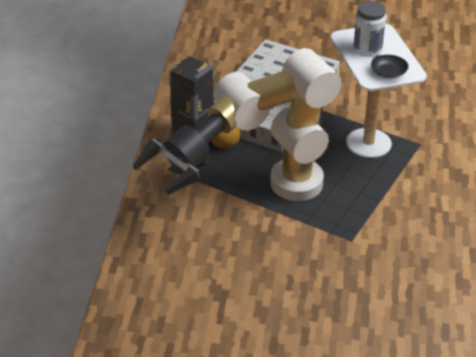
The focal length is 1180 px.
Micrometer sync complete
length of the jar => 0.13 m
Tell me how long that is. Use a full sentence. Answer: The overall length of the jar works out to 0.13 m.
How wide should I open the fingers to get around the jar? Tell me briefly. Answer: Measured across, the jar comes to 0.07 m.
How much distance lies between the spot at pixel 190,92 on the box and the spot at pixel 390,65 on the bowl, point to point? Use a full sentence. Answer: Between the spot at pixel 190,92 on the box and the spot at pixel 390,65 on the bowl, the distance is 0.48 m.
